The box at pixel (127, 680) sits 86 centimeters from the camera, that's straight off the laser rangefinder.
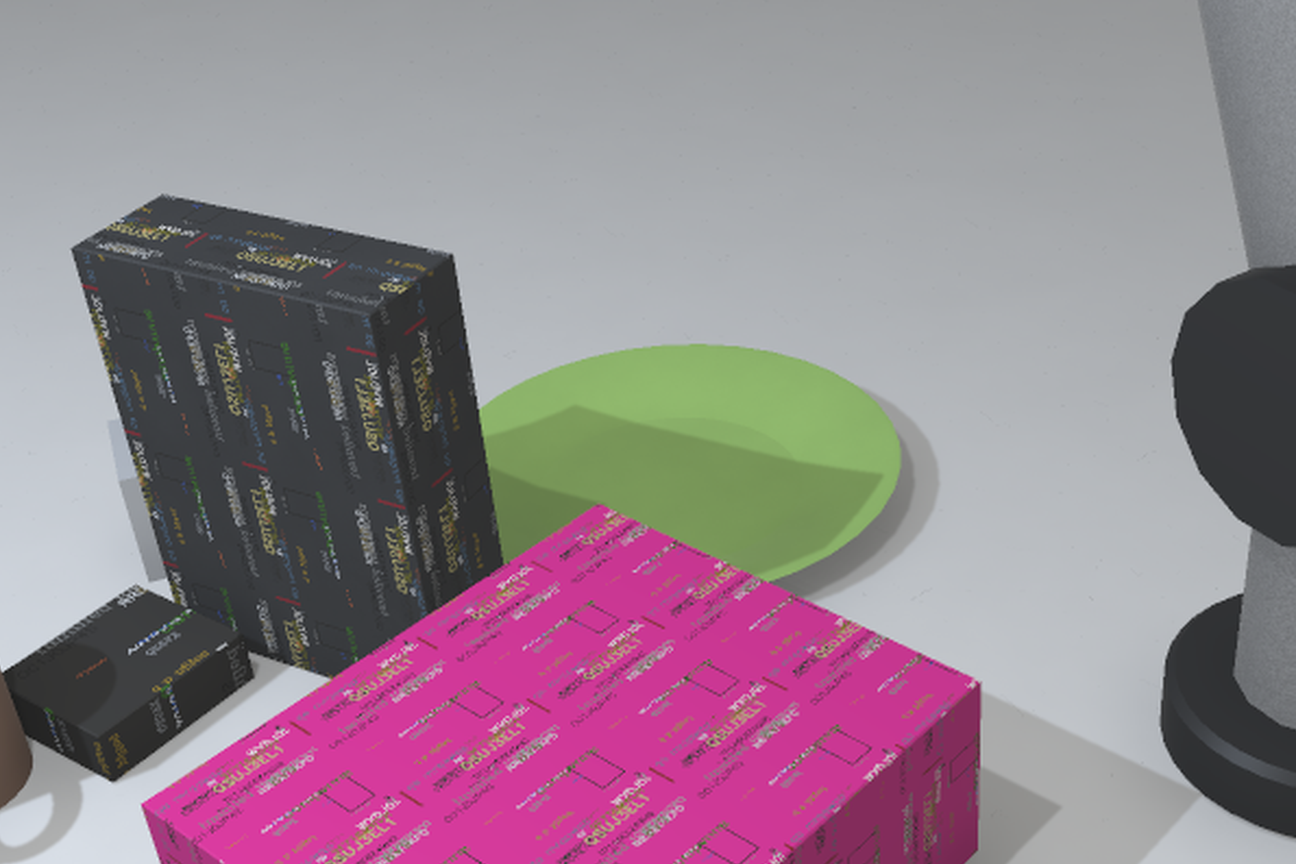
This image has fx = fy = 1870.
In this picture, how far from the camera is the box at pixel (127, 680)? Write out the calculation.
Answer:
Distance ~ 86.0 cm (given)
Answer: 86.0 cm
